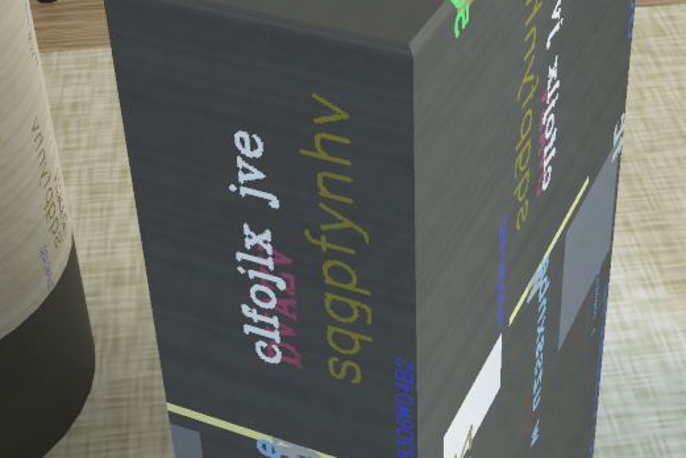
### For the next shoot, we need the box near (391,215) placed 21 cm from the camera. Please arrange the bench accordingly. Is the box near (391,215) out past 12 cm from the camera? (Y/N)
Y

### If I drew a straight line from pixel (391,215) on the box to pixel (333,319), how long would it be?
The vector from pixel (391,215) on the box to pixel (333,319) has a length of 2 cm.

